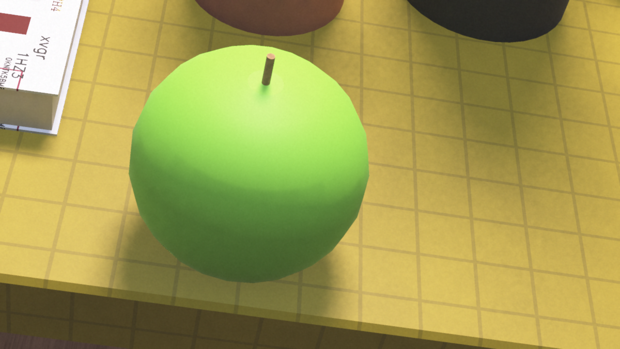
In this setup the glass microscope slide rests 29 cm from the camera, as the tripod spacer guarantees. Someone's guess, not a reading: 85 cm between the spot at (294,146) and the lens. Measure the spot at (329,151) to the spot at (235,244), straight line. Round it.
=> 4 cm.
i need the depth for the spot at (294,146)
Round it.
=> 33 cm.
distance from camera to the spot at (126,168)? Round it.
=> 40 cm.
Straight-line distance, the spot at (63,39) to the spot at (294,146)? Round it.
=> 12 cm.
